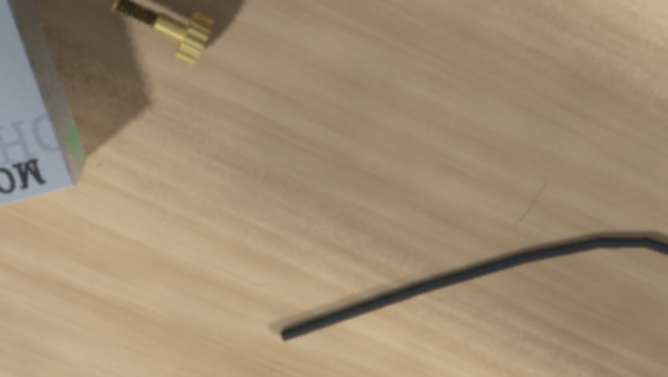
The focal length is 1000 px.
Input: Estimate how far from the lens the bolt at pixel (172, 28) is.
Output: ~27.8 cm
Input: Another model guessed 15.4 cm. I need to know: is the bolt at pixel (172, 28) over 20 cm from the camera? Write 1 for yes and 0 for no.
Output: 1
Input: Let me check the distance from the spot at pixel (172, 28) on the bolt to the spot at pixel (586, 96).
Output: ~12.6 cm
